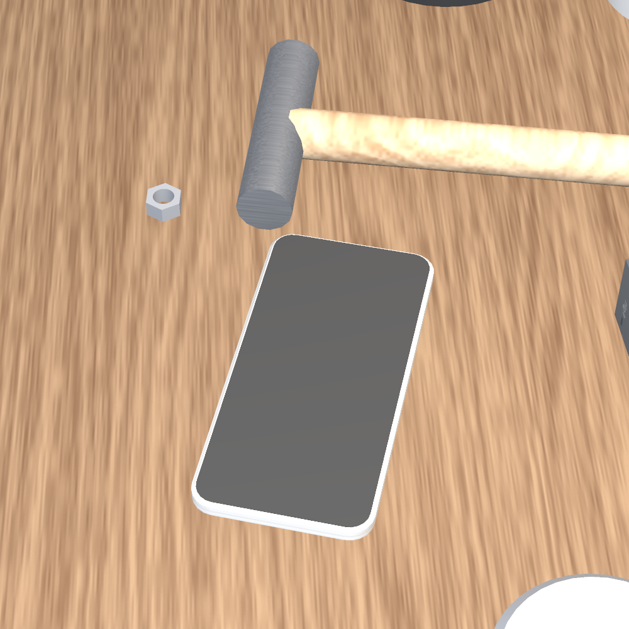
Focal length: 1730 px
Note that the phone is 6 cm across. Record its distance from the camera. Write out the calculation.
Real span = 6.0 cm (from the question)
Edge pixels: (231, 364), (403, 406)
Span in pixels = sqrt((403 - 231)^2 + (406 - 364)^2) = 177 px
Depth = focal length * real span / span in pixels = 1730 * 6.0 / 177 = 58.6 cm
